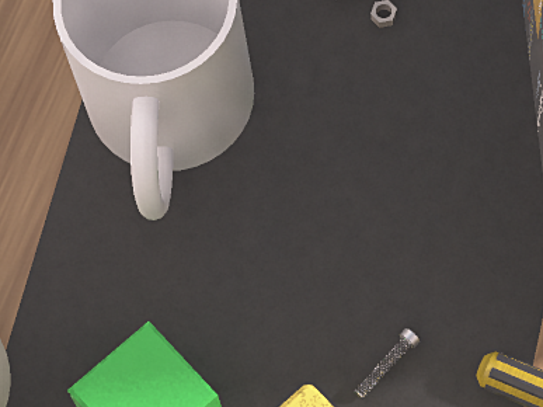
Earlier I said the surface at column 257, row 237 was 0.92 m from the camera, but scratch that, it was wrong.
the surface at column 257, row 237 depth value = 0.835 m.
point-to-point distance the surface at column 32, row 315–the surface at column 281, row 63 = 0.146 m.
